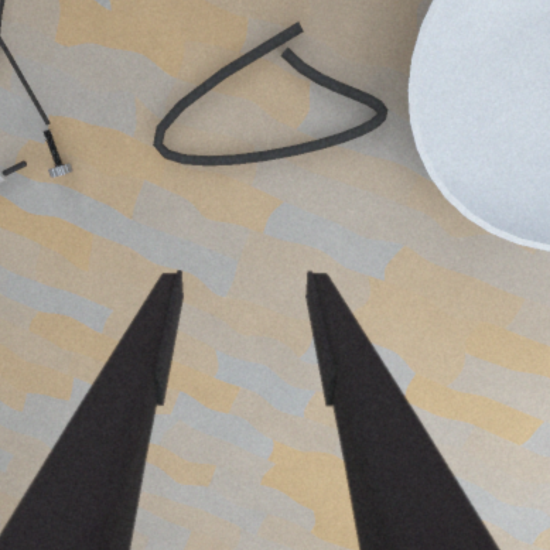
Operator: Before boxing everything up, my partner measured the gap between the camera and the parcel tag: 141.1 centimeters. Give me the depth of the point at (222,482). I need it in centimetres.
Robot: 40
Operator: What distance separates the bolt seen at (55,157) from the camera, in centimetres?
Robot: 30.6
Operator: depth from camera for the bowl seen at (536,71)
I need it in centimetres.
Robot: 26.8
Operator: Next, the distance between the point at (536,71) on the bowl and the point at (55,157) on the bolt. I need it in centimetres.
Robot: 27.4
